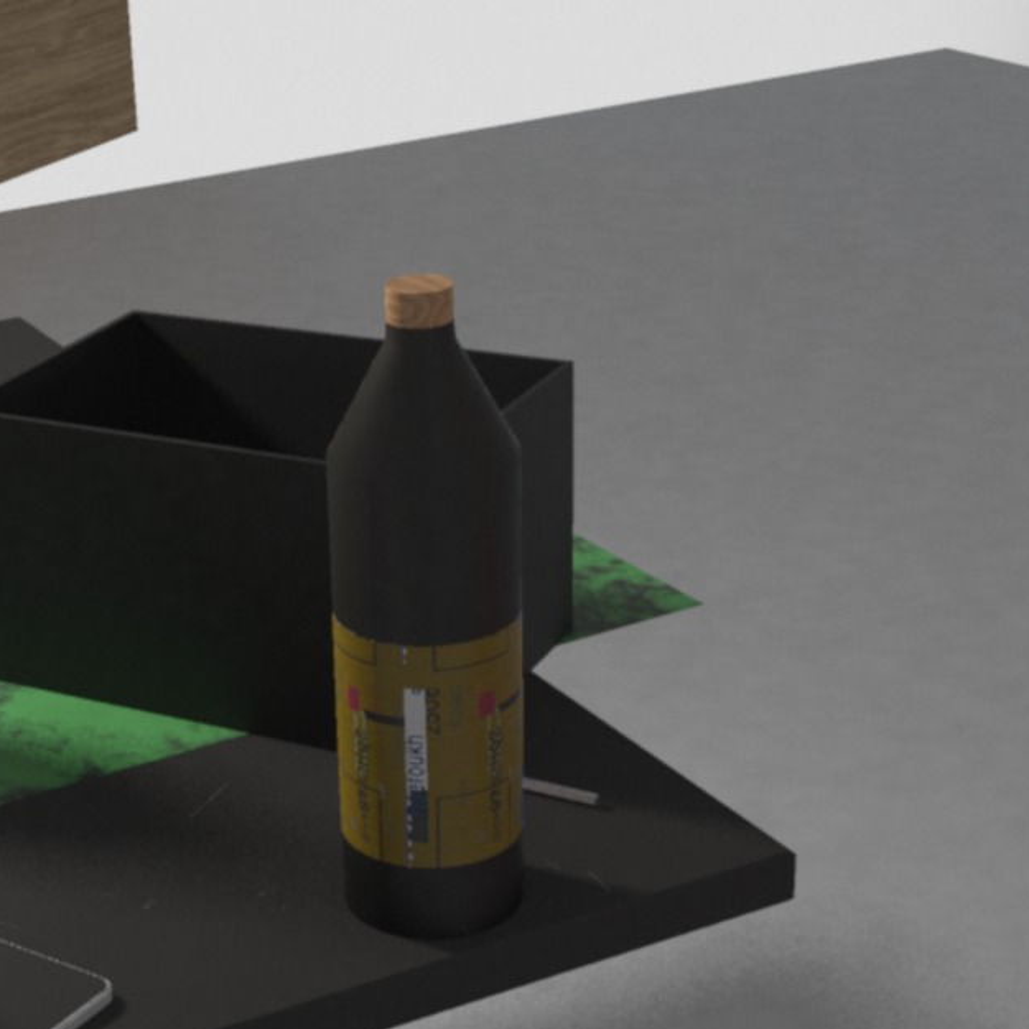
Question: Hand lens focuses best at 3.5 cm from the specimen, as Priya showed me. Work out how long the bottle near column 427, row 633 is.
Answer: Around 31.7 cm.

